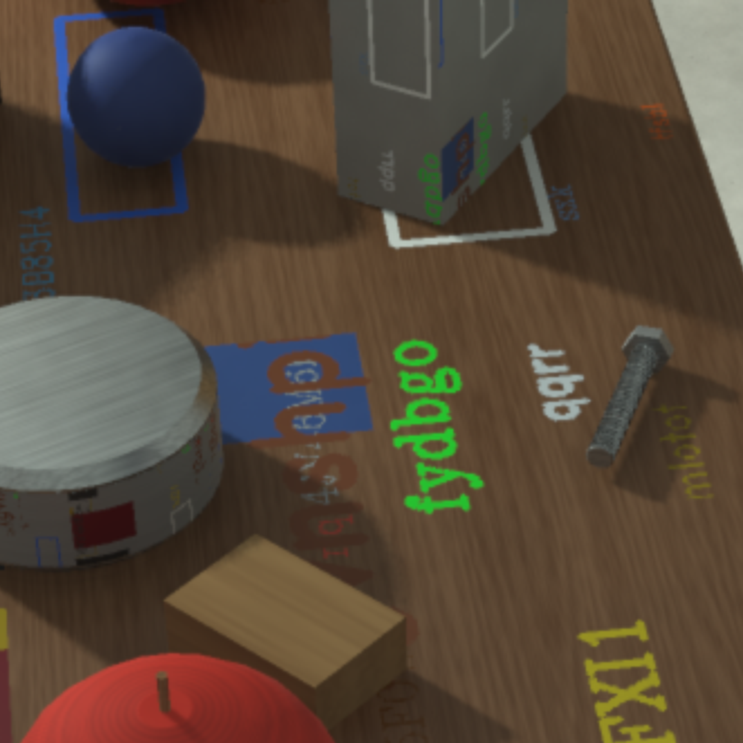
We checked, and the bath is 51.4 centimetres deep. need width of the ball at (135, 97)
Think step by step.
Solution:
Distance ≈ 102.6 cm
Edge pixels: (68, 97), (205, 97)
Size in pixels = 205 - 68 = 137 px
Focal length ≈ 3360 px
Physical size = distance × size in pixels / focal length = 102.6 × 137 / 3360 = 4.2 cm
